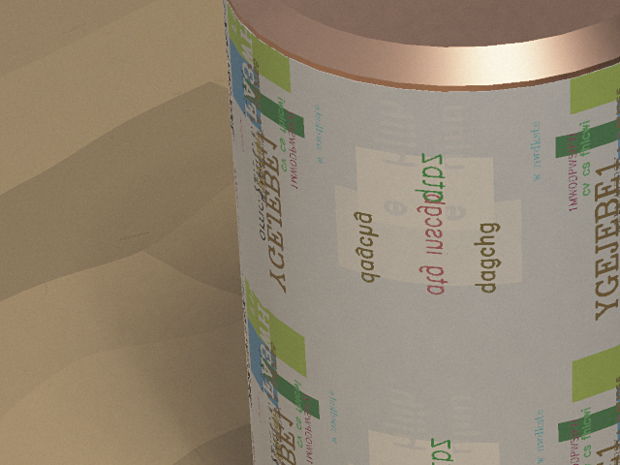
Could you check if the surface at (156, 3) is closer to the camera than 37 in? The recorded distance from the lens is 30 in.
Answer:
yes
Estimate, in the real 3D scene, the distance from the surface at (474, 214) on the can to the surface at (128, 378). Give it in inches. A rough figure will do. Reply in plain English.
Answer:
Straight line: 5 in.
